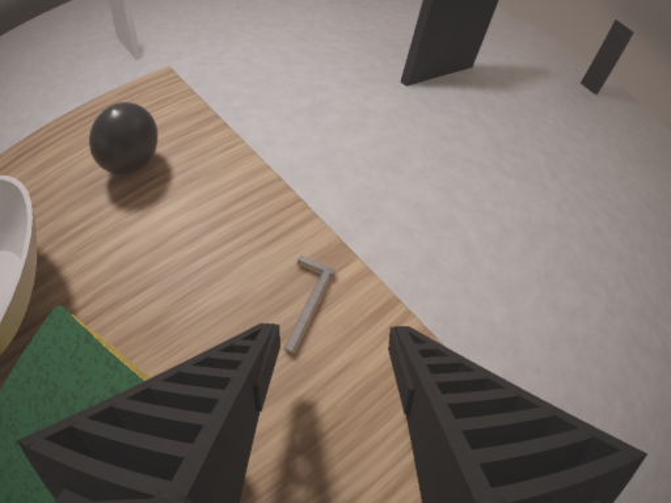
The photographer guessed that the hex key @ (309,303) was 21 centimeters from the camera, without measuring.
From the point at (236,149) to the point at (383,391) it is 15.8 centimeters.
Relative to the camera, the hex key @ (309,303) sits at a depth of 14.6 centimeters.
